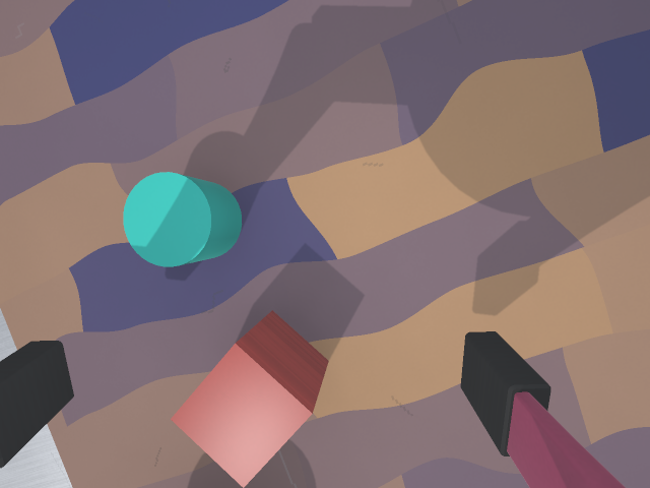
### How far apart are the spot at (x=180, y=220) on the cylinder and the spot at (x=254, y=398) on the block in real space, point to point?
4.8 cm.

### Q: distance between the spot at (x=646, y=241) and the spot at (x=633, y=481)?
6.9 cm.

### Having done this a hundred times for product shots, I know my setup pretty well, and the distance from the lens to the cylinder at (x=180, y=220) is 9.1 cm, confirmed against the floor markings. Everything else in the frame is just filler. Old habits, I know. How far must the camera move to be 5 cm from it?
4.1 cm.

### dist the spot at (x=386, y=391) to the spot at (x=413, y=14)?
11.1 cm.

